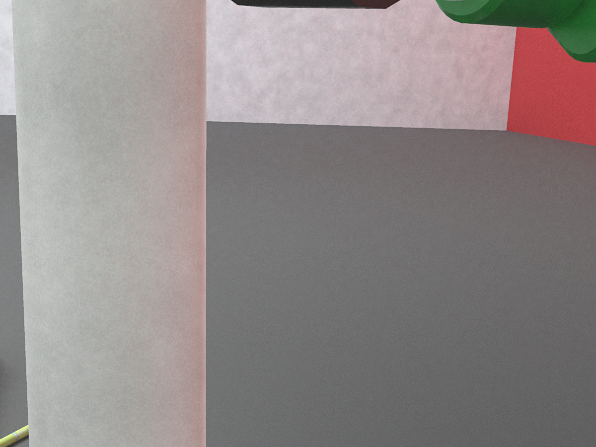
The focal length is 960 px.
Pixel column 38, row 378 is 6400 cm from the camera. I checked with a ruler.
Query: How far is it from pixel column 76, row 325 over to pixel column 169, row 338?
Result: Roughly 2.3 cm.
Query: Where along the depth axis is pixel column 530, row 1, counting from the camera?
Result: Roughly 37.5 cm.
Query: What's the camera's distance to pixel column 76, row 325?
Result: About 22.9 cm from the camera.
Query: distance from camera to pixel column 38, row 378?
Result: I think there's been a mix-up: it looks like 23.8 cm, not 6400 cm.
